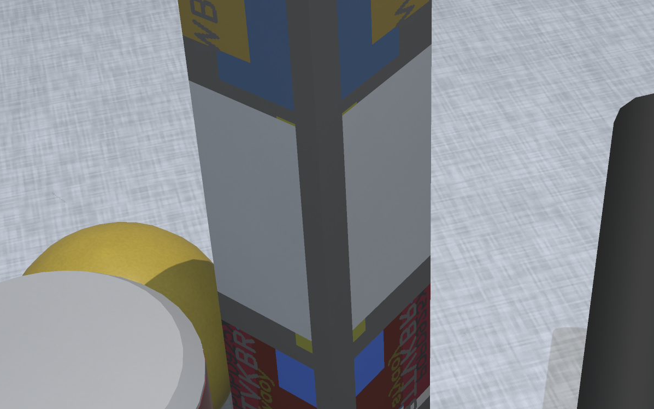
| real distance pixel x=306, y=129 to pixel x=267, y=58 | 1.8 cm |
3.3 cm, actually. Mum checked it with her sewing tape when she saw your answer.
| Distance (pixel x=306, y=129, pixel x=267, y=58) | 3.3 cm |
